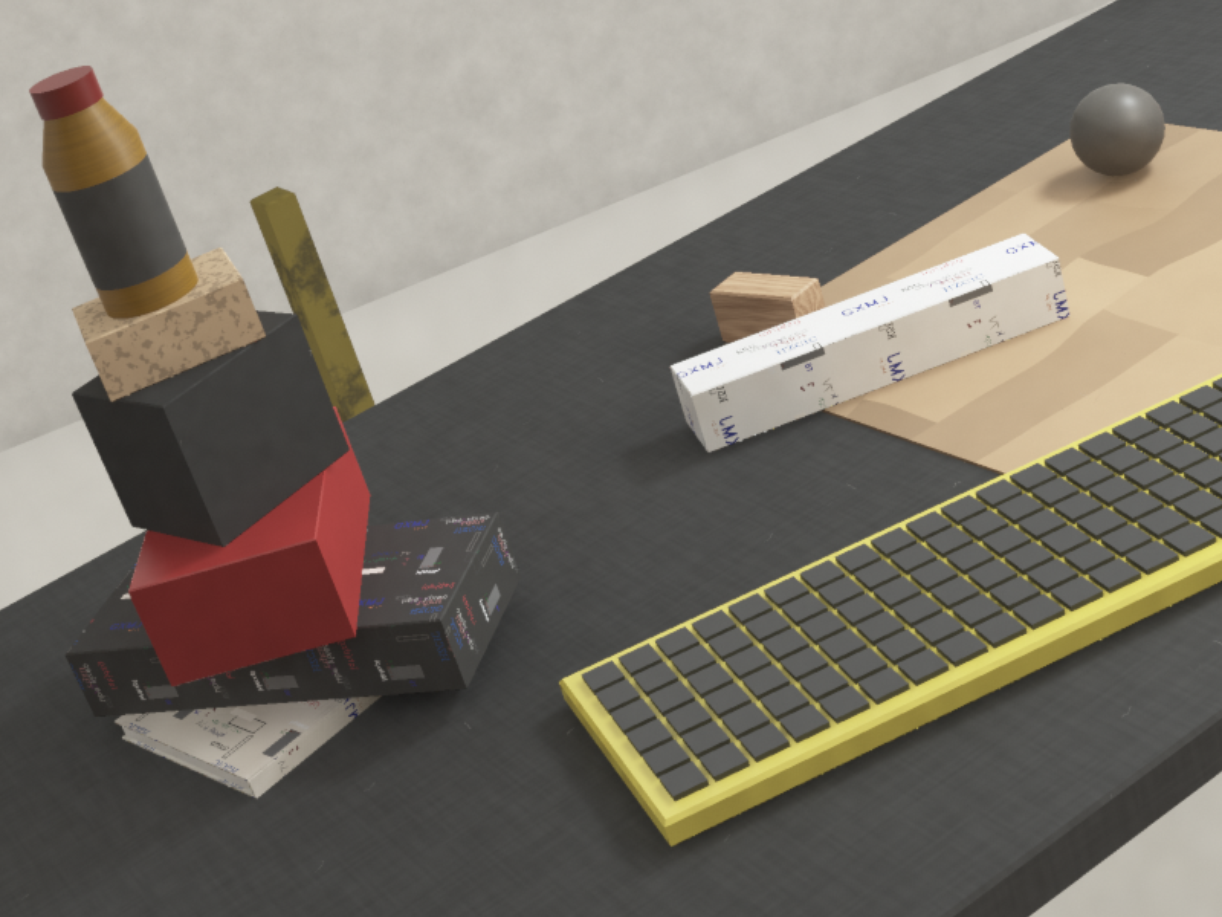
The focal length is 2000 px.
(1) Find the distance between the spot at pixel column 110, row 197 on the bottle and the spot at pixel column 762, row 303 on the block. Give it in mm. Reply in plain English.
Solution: The spot at pixel column 110, row 197 on the bottle and the spot at pixel column 762, row 303 on the block are 432 millimetres apart.
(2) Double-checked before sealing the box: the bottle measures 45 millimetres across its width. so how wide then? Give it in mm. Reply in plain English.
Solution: In reality, the bottle is 45 millimetres wide.
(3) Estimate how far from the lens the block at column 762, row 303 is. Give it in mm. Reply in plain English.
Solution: The scene depth at the block at column 762, row 303 is 1173 millimetres.
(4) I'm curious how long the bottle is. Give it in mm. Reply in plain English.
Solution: The true length of the bottle, not its pixel size, is 114 millimetres.
